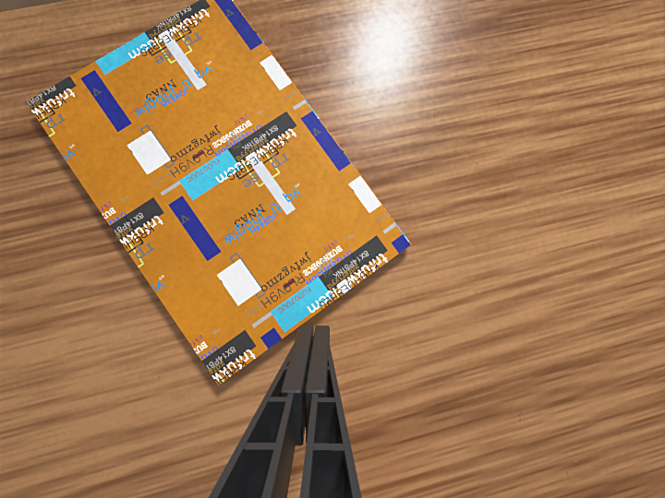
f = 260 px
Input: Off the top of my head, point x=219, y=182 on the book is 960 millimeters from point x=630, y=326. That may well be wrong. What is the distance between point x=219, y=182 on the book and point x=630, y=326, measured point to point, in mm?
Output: 339 millimeters
